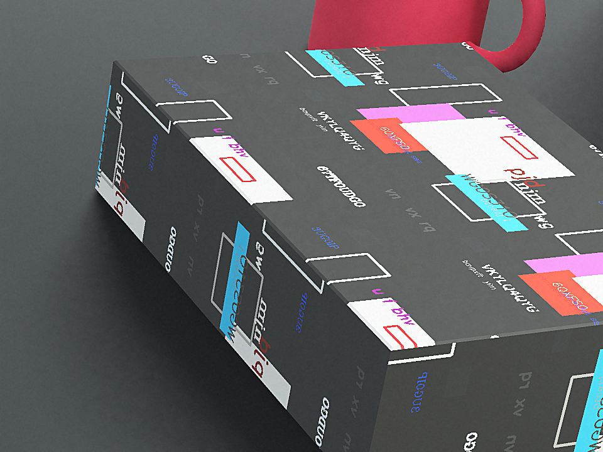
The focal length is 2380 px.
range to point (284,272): 0.807 meters.
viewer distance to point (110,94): 0.919 meters.
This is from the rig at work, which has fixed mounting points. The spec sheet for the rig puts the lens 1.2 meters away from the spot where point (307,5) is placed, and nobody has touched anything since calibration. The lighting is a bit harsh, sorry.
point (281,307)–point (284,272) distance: 0.014 meters.
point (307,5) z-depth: 1.2 meters.
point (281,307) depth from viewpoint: 0.844 meters.
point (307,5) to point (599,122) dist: 0.167 meters.
